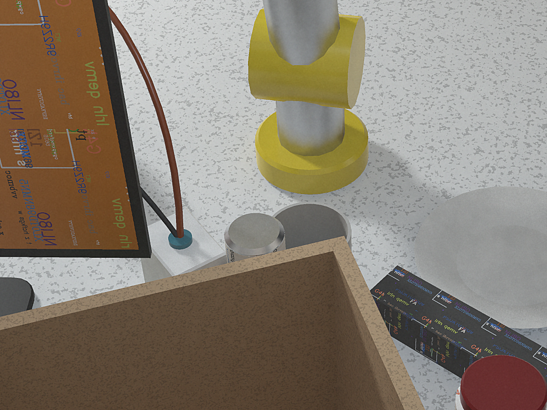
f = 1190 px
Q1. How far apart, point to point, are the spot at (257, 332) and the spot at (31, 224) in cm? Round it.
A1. 22

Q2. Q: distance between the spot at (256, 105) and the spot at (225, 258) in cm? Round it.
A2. 35

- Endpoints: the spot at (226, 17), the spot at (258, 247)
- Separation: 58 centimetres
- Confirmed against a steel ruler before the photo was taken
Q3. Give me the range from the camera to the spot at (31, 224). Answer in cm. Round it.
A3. 102

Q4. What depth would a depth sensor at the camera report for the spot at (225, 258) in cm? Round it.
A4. 109

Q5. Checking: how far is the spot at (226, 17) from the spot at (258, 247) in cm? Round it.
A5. 58

